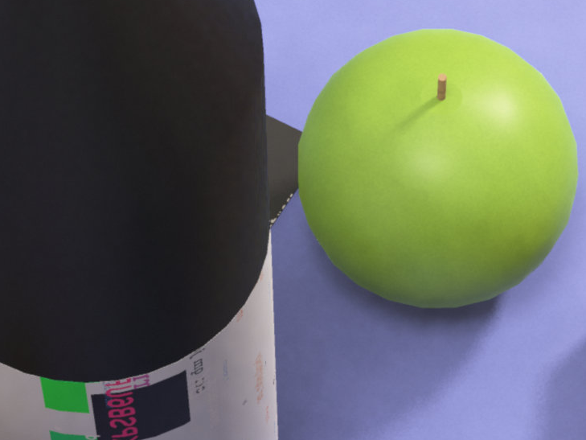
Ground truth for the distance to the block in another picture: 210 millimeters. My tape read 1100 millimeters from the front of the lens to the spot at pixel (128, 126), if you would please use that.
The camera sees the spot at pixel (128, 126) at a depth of 1100 millimeters.
